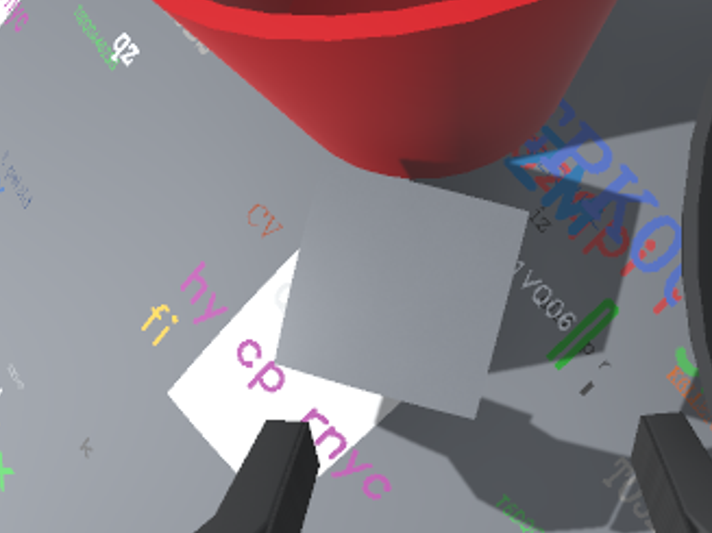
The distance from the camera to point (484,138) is 9.8 centimetres.
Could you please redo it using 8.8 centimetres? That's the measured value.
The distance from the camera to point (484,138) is 8.8 centimetres.
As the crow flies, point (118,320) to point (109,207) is 3.1 centimetres.
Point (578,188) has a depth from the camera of 10.9 centimetres.
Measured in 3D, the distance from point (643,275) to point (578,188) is 2.6 centimetres.
